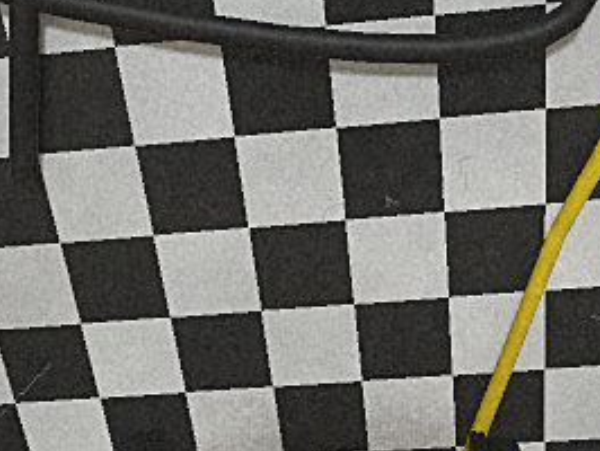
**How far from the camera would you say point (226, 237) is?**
about 155 millimetres

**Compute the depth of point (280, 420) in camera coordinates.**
about 174 millimetres

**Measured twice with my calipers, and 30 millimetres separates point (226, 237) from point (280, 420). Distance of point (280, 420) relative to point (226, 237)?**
30 millimetres

